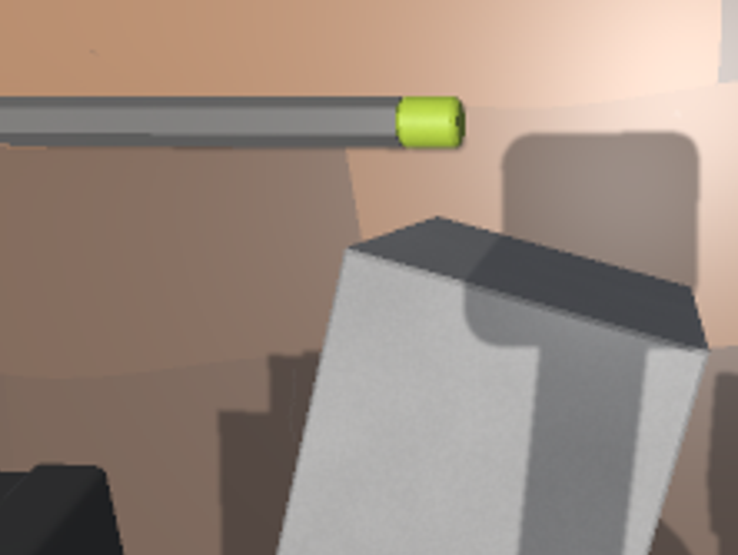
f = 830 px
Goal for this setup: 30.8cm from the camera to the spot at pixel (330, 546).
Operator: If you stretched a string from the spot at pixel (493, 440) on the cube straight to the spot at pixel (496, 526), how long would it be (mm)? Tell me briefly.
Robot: Approximately 13 millimetres.
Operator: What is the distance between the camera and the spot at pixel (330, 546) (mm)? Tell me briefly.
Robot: It's about 127 millimetres away.
